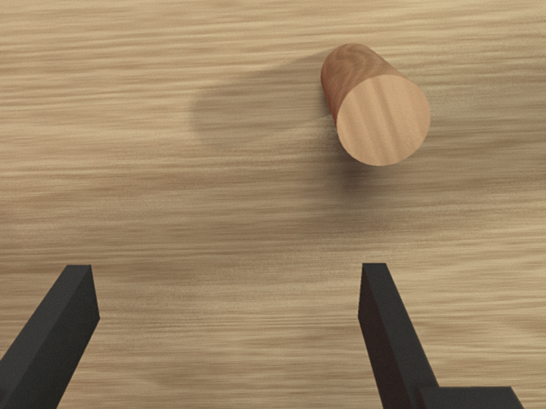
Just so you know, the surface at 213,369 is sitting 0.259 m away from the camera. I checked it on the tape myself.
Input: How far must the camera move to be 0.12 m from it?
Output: 0.139 m.
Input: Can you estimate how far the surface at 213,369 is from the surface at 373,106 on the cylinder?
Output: 0.181 m.
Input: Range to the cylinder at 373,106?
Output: 0.129 m.
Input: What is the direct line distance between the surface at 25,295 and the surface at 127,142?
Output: 0.098 m.
